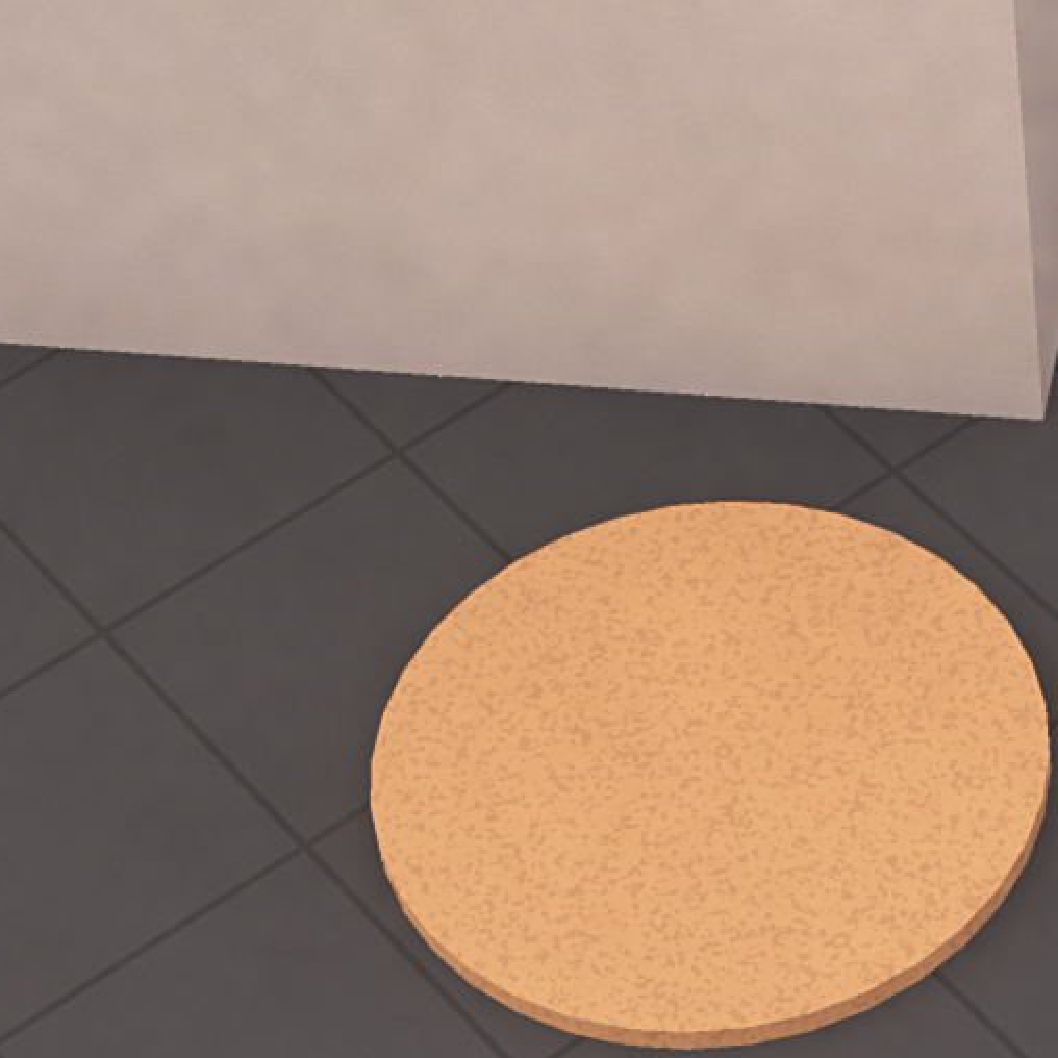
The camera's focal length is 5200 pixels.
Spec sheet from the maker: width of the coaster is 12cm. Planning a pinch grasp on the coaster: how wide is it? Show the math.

Actual span ≈ 12.0 cm, as given
There's nothing to calculate: the width is 12.0 cm.
